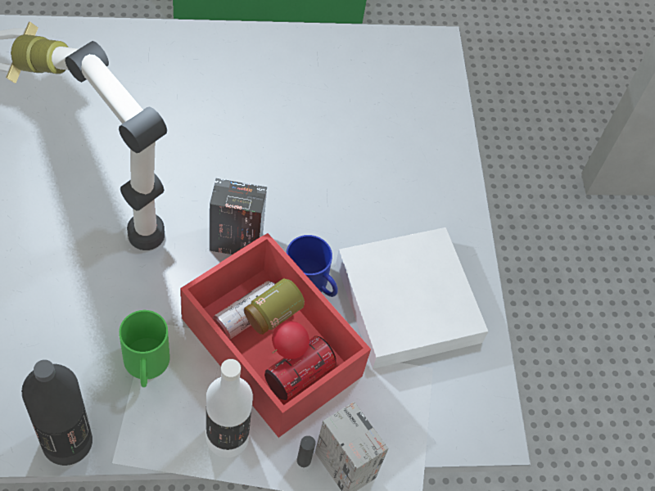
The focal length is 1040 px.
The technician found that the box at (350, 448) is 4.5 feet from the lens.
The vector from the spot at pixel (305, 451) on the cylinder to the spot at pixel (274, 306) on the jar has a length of 0.7 feet.
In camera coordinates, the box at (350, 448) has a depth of 4.5 feet.
